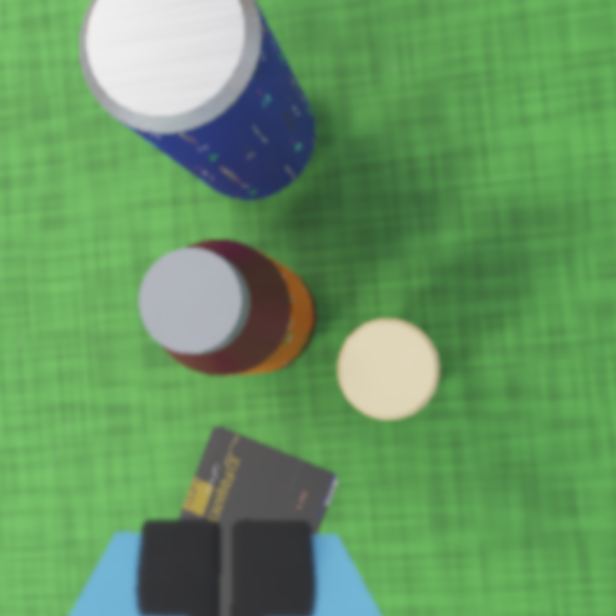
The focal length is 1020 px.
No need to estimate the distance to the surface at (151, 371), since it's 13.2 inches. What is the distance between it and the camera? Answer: 13.2 inches
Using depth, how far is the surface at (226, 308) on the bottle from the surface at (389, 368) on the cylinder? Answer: approximately 1.9 inches
